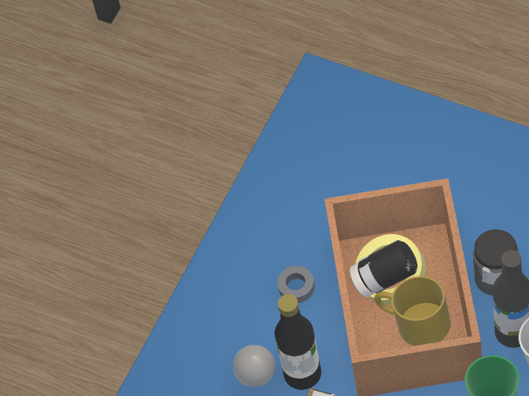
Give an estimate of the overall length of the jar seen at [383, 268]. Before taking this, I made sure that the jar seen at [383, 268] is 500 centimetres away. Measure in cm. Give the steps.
Distance from the camera ≈ 500.0 cm (your figure)
Endpoints: (354, 284), (413, 253)
Span in the image = √((413 - 354)² + (284 - 253)²) = 67 px
Focal length ≈ 2270 px
Physical span = distance from the camera · span in the image / focal length = 500.0 · 67 / 2270 = 14.8 cm
